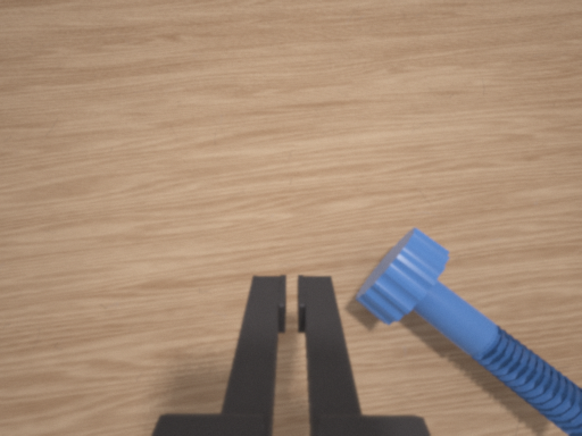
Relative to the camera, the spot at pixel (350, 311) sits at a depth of 15.4 cm.
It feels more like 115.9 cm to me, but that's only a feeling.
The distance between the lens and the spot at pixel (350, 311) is 15.4 cm.
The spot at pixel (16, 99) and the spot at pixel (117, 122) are 9 cm apart.
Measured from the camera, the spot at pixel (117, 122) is 20.7 cm away.
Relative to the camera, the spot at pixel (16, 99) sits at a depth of 21.6 cm.
